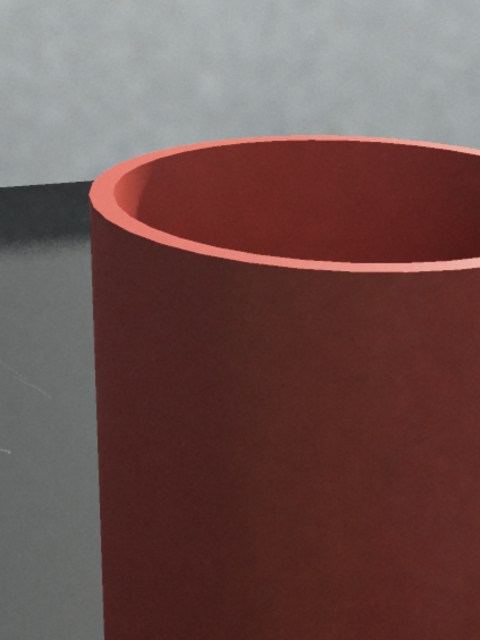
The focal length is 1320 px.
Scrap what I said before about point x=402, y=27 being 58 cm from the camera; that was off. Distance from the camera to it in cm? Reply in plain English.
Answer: Roughly 57 cm from the viewpoint.
